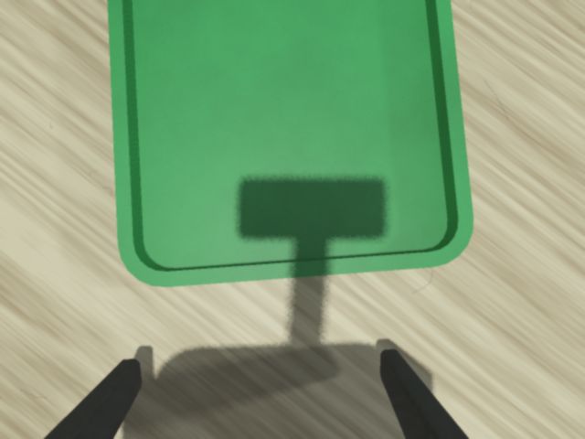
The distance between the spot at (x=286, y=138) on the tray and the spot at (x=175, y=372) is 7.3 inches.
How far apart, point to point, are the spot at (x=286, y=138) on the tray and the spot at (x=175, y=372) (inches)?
7.3 inches
